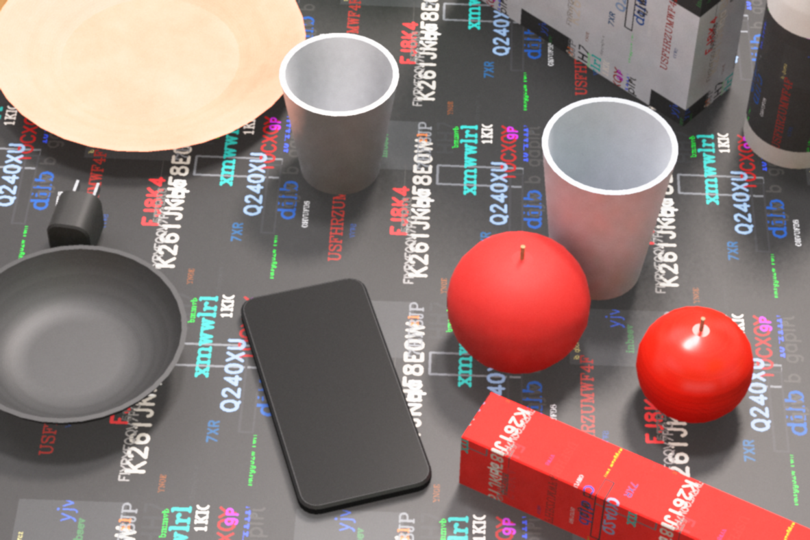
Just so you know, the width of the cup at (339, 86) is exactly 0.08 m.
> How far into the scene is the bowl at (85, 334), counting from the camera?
The camera is 1.58 m from the bowl at (85, 334).
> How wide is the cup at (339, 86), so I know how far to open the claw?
0.08 m
